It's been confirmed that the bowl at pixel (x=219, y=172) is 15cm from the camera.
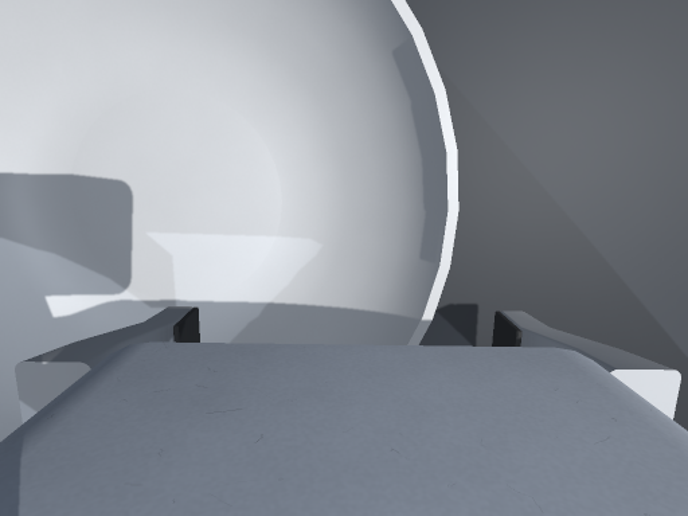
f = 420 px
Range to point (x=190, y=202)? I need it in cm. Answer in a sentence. Relative to the camera, point (x=190, y=202) sits at a depth of 15.2cm.
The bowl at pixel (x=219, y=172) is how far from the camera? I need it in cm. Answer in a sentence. Relative to the camera, the bowl at pixel (x=219, y=172) sits at a depth of 15cm.
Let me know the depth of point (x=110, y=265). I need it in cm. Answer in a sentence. The depth of point (x=110, y=265) is 15.6cm.
